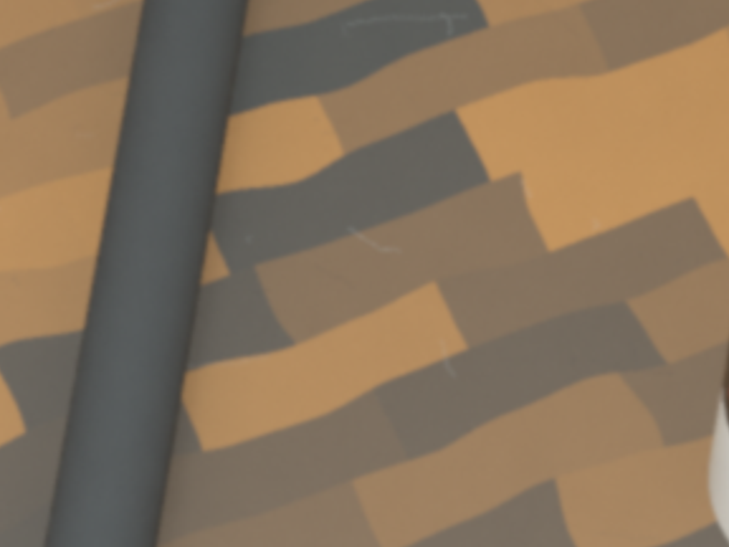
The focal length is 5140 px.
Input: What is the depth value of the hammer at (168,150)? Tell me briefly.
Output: I'd estimate 1190 millimetres.
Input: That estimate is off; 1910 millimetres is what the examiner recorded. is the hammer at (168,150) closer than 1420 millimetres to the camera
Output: No.
